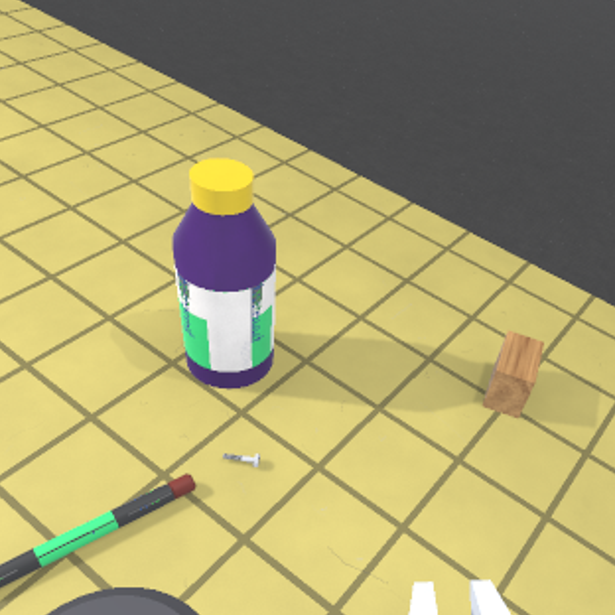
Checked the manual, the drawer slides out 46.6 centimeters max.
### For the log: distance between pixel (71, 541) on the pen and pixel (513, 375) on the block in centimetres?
24.8

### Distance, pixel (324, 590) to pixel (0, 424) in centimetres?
19.7

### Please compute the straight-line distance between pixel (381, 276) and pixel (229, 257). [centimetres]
17.7

